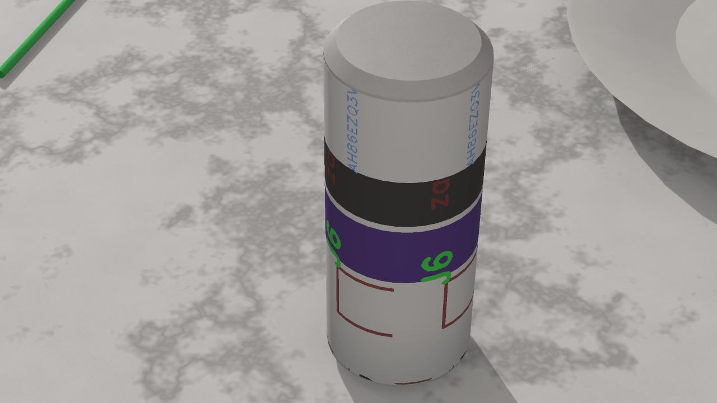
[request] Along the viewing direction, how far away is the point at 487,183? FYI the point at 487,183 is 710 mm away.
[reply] 710 mm
